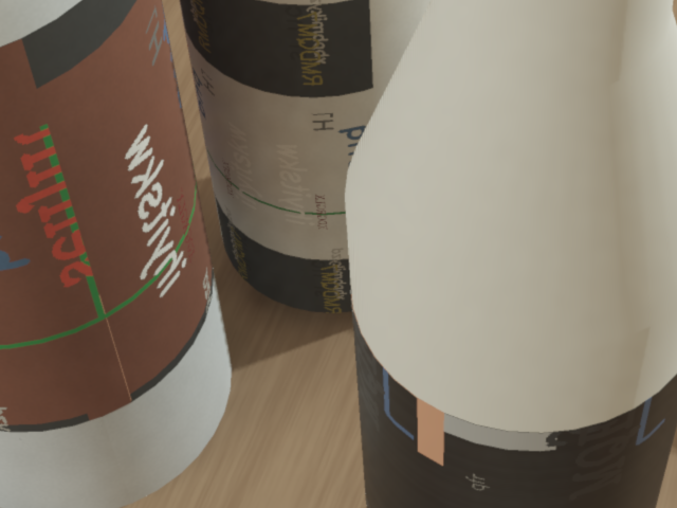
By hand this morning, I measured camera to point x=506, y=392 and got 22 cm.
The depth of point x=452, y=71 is 19 cm.
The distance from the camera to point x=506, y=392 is 22 cm.
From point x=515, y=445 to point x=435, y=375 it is 2 cm.
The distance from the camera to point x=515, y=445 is 23 cm.
